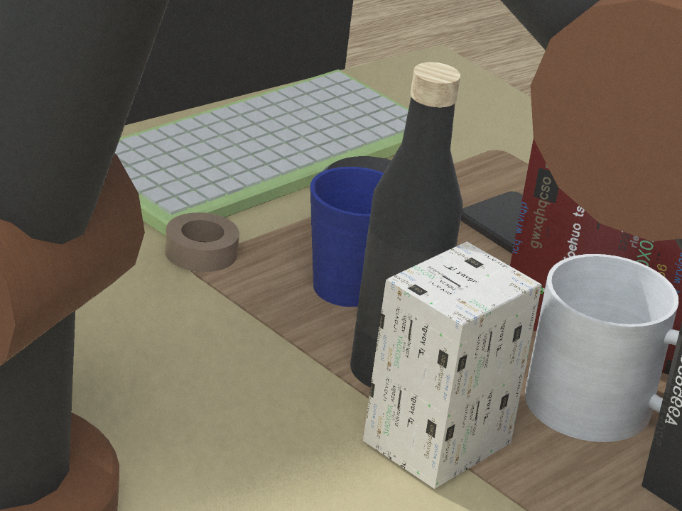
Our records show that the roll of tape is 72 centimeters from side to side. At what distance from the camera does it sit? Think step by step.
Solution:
72 centimeters can't be right, so I'll go by the picture.
Actual size ≈ 5.3 cm
Edge pixels: (166, 239), (238, 244)
Size in the image = √((238 - 166)² + (244 - 239)²) = 72 px
Focal length ≈ 1820 px
Depth = focal length × actual size / size in the image = 1820 × 5.3 / 72 = 134.0 cm
